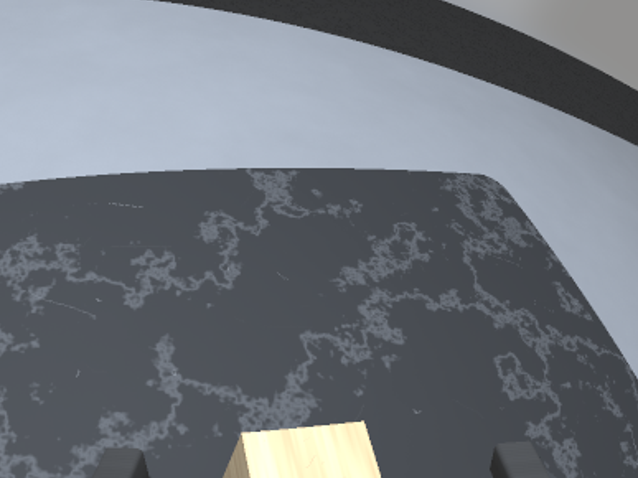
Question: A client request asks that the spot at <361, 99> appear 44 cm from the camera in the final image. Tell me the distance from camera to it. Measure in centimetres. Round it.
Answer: The depth is 35 cm.

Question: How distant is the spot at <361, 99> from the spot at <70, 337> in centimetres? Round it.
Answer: Roughly 25 cm in a straight line.

